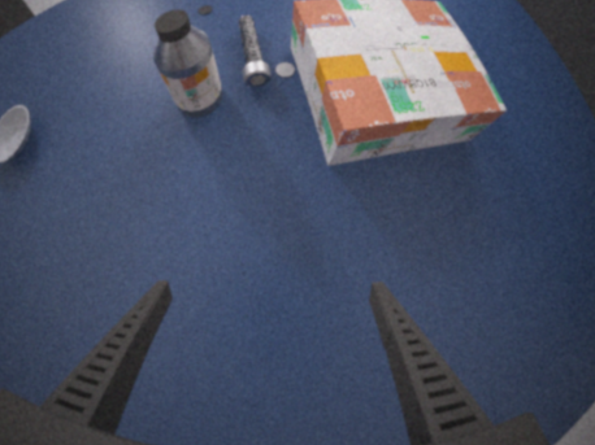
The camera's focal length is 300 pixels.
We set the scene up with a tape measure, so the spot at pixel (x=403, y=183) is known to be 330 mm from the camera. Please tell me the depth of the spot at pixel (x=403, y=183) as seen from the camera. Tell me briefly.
That's 330 mm.
